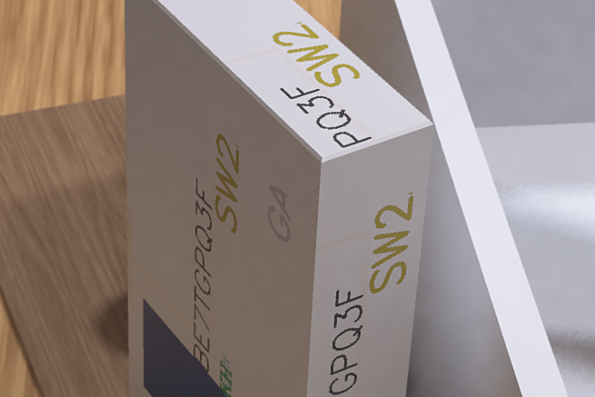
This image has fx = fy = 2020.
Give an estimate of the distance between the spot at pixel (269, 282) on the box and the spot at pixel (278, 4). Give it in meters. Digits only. 0.077
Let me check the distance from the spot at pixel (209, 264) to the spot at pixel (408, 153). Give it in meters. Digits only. 0.088
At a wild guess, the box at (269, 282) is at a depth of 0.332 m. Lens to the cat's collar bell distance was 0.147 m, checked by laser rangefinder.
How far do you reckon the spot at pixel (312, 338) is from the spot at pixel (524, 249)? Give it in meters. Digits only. 0.249
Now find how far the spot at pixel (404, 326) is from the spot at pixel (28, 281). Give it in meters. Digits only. 0.232
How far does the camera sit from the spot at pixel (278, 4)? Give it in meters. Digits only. 0.561
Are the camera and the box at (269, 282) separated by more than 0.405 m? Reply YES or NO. YES
